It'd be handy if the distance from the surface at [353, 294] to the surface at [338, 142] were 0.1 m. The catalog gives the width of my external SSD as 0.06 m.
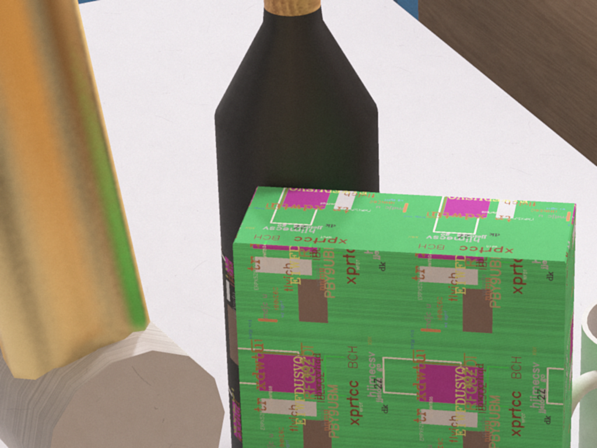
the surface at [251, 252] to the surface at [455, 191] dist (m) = 0.53
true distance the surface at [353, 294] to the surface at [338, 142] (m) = 0.09
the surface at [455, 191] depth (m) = 1.76
